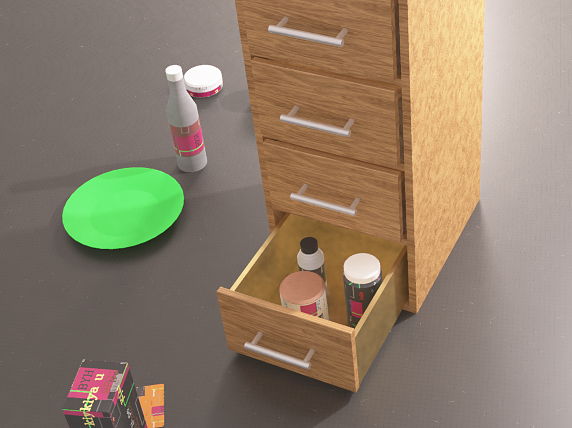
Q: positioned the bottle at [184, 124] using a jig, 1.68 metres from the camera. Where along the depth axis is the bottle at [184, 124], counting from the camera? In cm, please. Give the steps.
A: Distance = 168.0 cm (given)
There's nothing to calculate: the depth is 168.0 cm.
